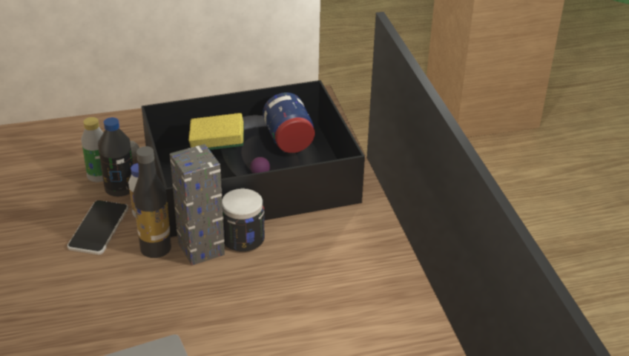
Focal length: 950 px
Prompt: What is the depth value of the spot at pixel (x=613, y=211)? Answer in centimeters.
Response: Approximately 316 centimeters.

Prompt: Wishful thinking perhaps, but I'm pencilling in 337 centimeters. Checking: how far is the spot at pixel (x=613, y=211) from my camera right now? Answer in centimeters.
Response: Approximately 316 centimeters.

